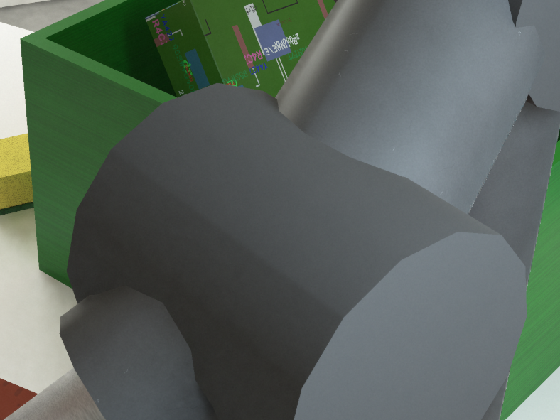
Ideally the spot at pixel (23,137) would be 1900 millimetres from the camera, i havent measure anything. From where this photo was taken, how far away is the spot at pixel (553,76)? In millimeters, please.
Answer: About 554 millimetres
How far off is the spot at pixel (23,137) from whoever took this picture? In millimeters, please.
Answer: About 1294 millimetres
